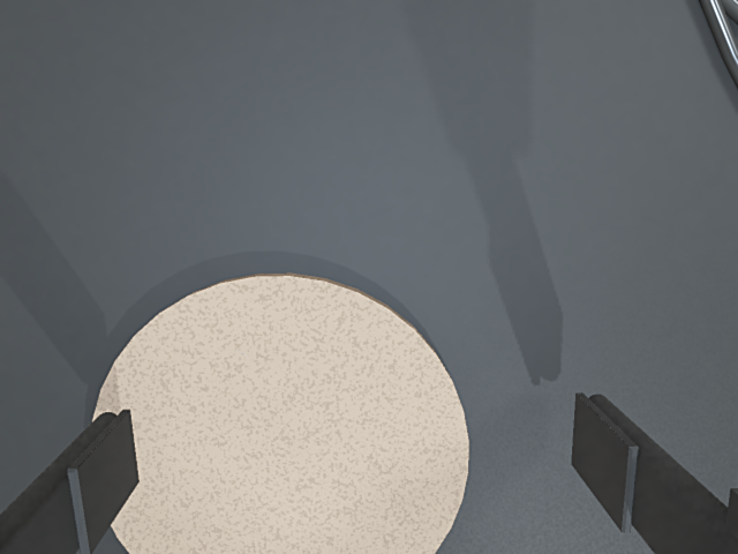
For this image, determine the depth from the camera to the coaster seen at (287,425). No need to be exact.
0.13 m.
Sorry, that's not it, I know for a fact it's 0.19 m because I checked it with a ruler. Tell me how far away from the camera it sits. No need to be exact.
0.19 m.
